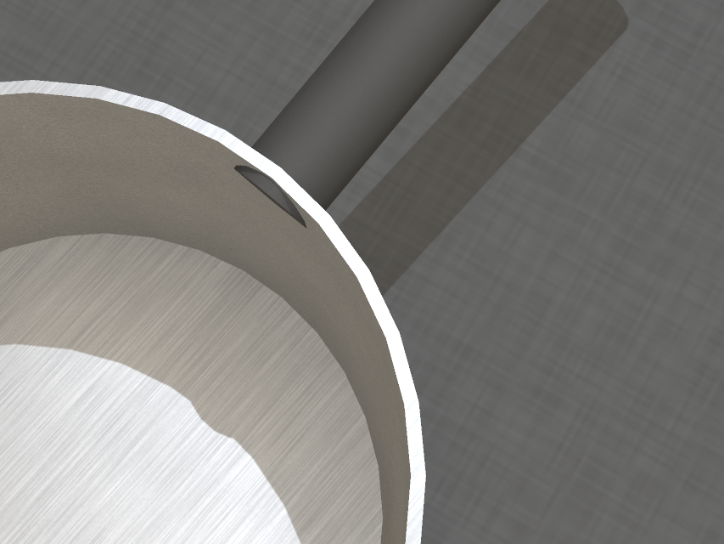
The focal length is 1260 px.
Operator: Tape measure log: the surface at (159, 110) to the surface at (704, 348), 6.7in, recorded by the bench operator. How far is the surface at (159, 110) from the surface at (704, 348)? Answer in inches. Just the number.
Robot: 6.7
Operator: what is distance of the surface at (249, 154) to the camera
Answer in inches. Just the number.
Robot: 10.4
